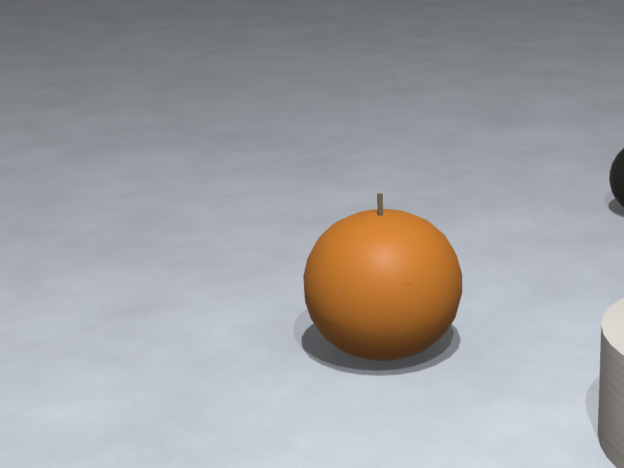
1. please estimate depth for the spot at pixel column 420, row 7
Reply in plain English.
The z-distance from the camera to the spot at pixel column 420, row 7 is 1615 mm.
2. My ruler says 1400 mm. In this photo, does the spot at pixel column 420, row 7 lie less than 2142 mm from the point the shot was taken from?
Yes
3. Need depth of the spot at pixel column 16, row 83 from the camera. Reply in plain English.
The scene depth at the spot at pixel column 16, row 83 is 1080 mm.
